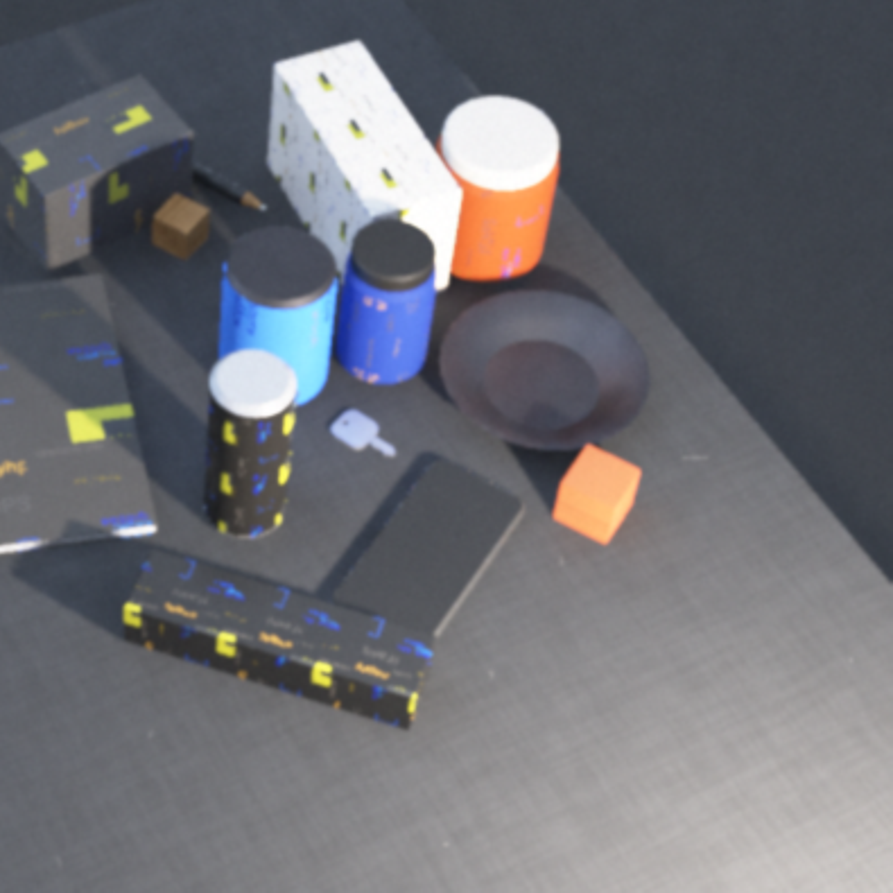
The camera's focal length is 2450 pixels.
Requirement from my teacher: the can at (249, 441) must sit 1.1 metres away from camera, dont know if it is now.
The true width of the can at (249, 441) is 0.05 metres.
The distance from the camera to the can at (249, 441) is 1.51 metres.
